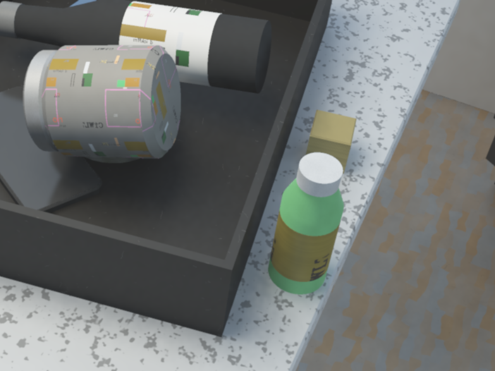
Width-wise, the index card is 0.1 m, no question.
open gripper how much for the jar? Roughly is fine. 0.08 m
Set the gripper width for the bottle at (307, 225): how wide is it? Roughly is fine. 0.04 m
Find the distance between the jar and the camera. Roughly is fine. 0.68 m
